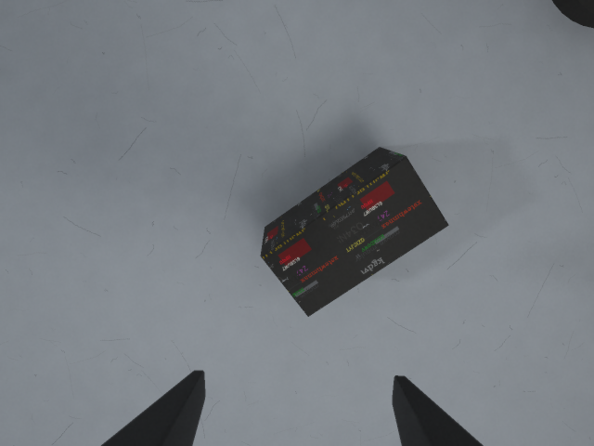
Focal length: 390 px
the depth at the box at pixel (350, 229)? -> ~0.21 metres.
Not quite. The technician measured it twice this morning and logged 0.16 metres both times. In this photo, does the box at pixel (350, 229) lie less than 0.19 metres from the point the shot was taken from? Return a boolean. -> True
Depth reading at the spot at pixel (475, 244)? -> ~0.21 metres.
